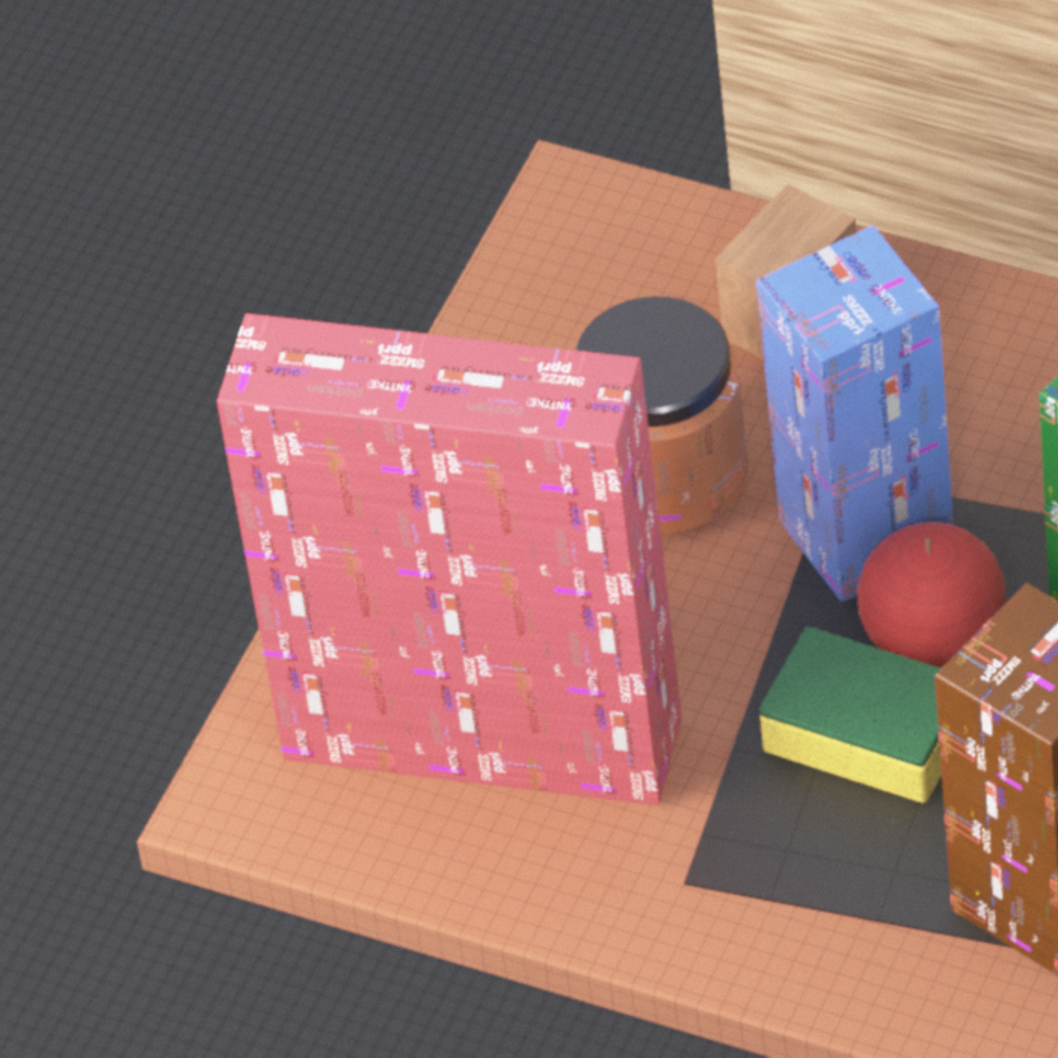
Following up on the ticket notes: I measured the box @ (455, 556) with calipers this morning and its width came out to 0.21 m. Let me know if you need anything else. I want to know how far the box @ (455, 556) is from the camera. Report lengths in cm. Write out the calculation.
Real size ≈ 21.0 cm (as stated)
Endpoints: (243, 536), (665, 583)
Size in the image = √((665 - 243)² + (583 - 536)²) = 425 px
Focal length ≈ 7260 px
Distance = focal length · real size / size in the image = 7260 · 21.0 / 425 = 358.7 cm
